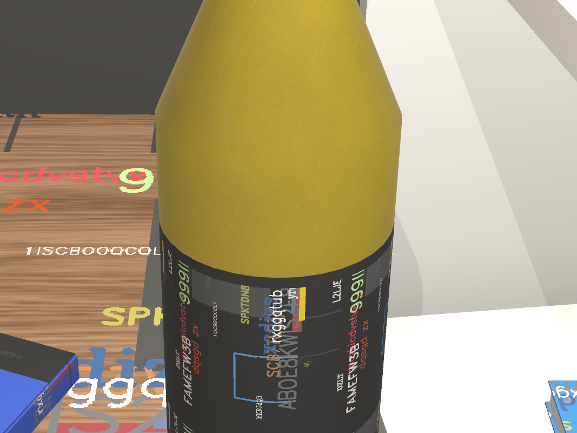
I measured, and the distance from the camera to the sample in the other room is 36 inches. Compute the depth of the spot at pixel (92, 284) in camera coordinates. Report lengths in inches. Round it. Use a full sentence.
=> The camera sees the spot at pixel (92, 284) at a depth of 24 inches.
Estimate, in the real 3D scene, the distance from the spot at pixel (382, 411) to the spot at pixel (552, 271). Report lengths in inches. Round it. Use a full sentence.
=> The spot at pixel (382, 411) and the spot at pixel (552, 271) are 5 inches apart.
